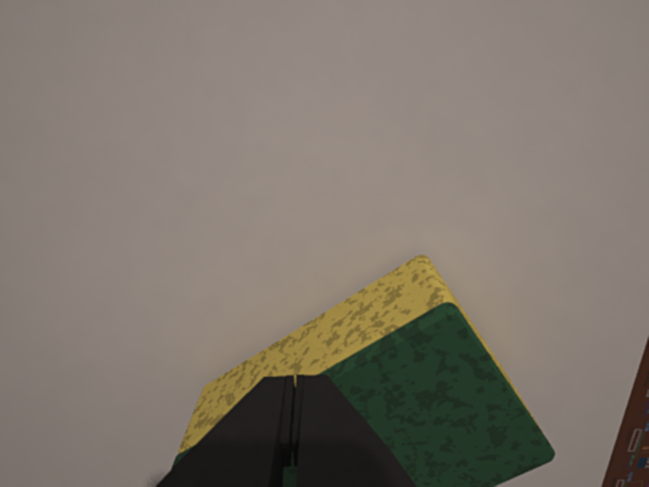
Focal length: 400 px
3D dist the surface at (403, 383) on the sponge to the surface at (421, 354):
0.4 inches.
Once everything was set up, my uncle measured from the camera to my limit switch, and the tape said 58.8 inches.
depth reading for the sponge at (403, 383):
4.7 inches.
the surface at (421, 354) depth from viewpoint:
4.6 inches.
